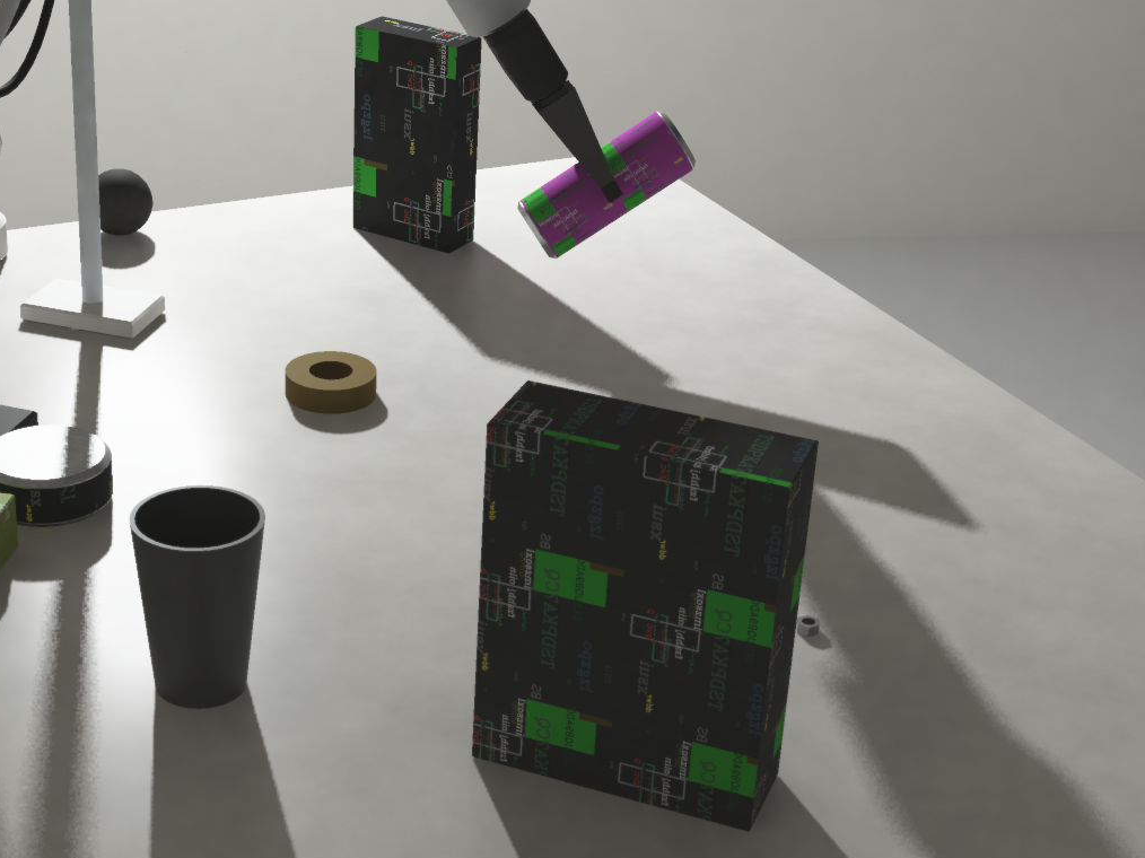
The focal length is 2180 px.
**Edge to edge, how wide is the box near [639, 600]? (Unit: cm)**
16.5 centimeters or so.

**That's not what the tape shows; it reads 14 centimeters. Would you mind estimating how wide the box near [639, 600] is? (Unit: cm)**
Based on your figure, 14 centimeters.

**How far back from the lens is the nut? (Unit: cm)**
111.9 centimeters.

